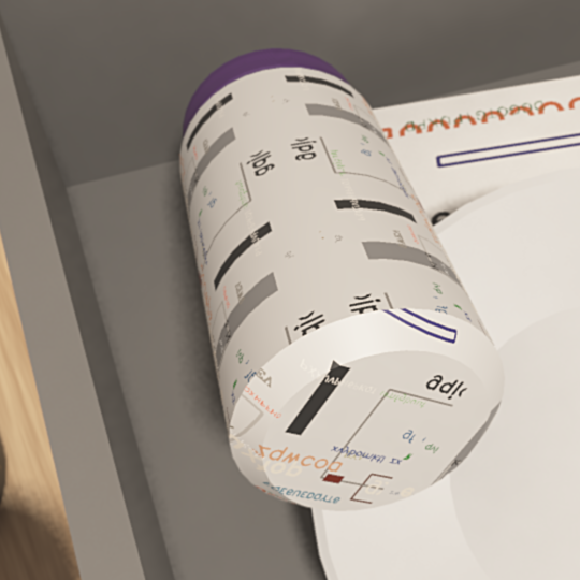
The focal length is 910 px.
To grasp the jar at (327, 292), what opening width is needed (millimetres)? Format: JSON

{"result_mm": 59}

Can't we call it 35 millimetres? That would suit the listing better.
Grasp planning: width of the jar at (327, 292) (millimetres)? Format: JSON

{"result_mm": 59}

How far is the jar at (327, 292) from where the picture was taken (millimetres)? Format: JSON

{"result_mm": 187}

